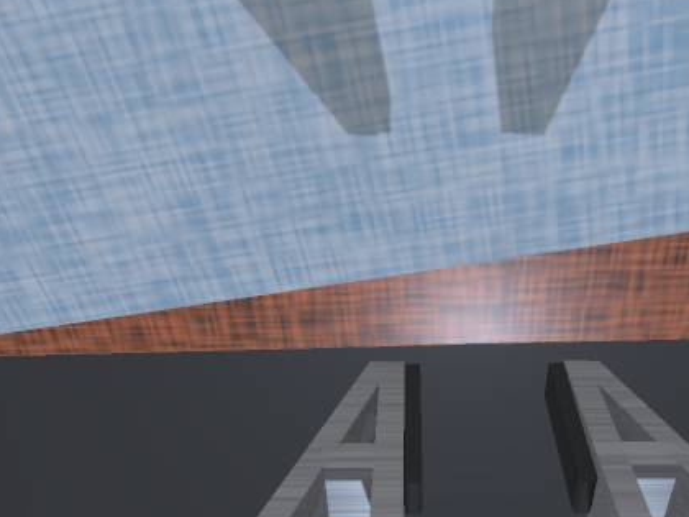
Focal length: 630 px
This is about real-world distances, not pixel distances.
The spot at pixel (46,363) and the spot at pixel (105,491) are 27.7 cm apart.
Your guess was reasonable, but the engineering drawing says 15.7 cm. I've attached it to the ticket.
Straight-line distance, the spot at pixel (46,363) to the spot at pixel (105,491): 15.7 cm.
